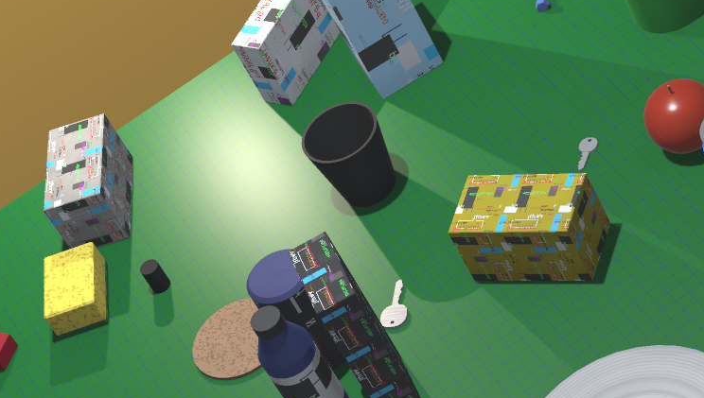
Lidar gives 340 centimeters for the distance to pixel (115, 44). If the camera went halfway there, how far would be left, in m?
1.7m
